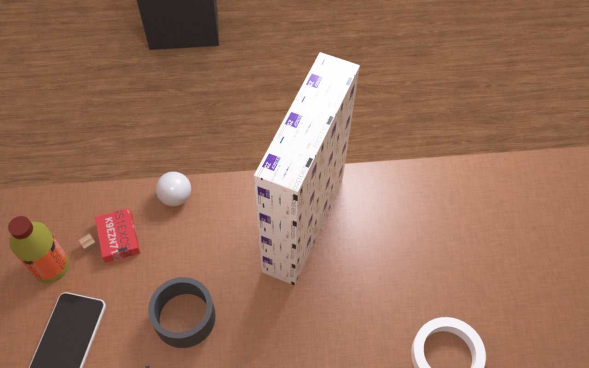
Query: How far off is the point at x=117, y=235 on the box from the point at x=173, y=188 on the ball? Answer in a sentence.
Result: The Euclidean distance from the point at x=173, y=188 on the ball to the point at x=117, y=235 on the box measures 11.5 cm.
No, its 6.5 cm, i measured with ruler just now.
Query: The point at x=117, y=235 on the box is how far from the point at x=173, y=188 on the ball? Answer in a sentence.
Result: In the real scene, the point at x=173, y=188 on the ball and the point at x=117, y=235 on the box are separated by 6.5 cm, point to point.
